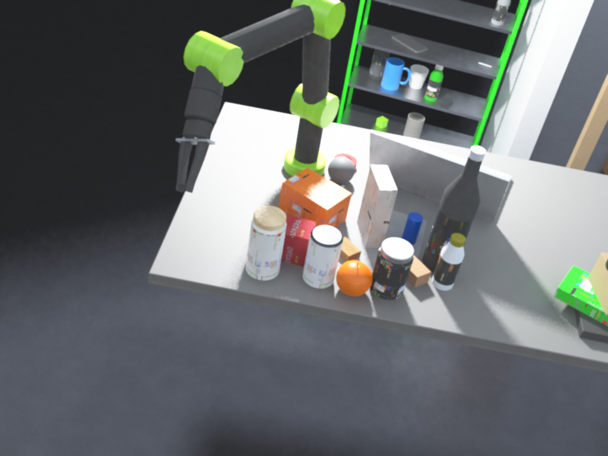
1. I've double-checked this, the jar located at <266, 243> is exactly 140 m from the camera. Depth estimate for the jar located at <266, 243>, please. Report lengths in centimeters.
Roughly 141 centimetres. The 140 m figure must have the wrong number or unit.
